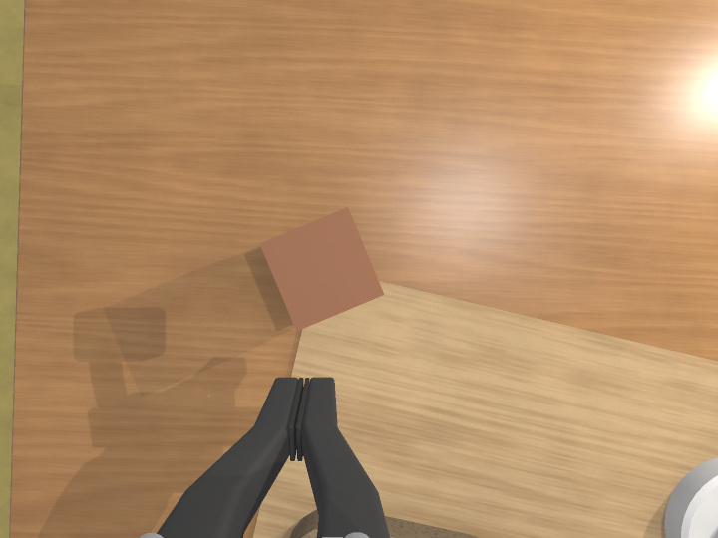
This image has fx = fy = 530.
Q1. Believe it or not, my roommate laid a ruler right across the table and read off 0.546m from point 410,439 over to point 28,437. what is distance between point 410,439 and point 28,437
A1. 0.546m

